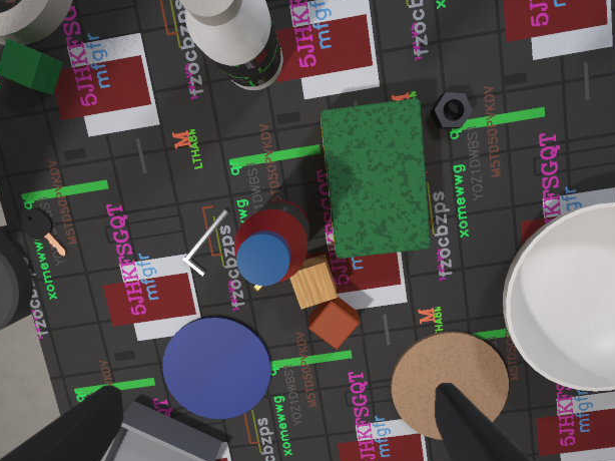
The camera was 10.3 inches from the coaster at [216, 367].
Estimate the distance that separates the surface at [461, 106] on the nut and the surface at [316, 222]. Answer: 4.2 inches
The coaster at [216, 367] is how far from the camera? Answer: 10.3 inches
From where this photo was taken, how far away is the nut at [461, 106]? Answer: 9 inches
